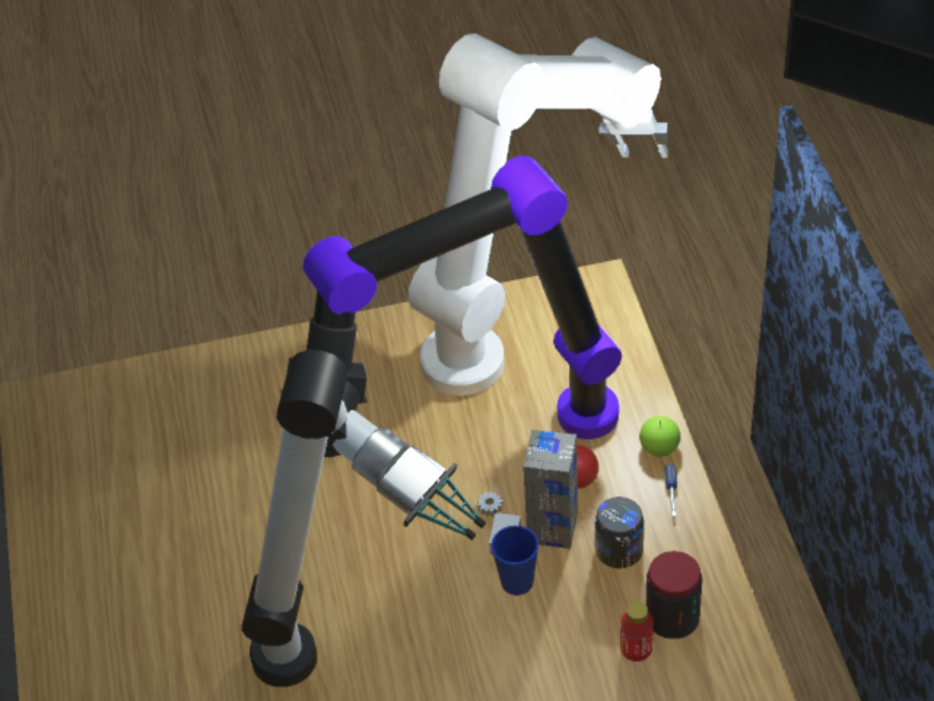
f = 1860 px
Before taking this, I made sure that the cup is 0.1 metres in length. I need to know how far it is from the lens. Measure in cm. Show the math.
Physical span ≈ 10.0 cm (given)
Edges: (515, 526), (515, 595)
Span in pixels = 595 - 526 = 69 px
Depth = focal length × physical span / span in pixels = 1860 × 10.0 / 69 = 269.6 cm
